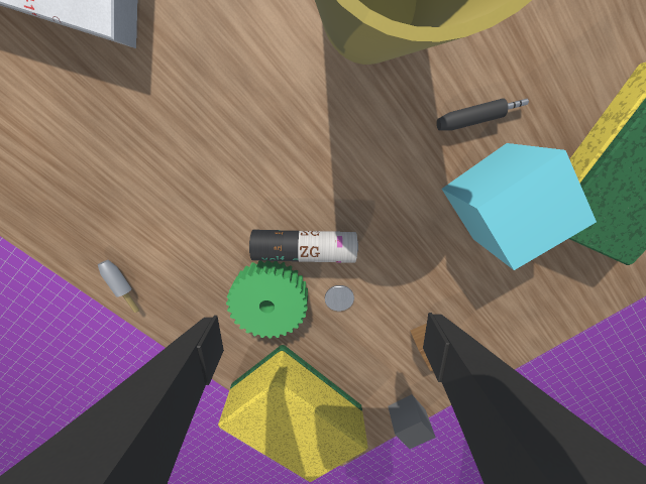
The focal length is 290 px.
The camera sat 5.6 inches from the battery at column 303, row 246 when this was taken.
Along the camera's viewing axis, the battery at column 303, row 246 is 5.6 inches out.
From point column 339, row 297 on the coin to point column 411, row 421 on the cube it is 4 inches.
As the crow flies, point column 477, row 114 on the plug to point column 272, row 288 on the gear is 5.1 inches.
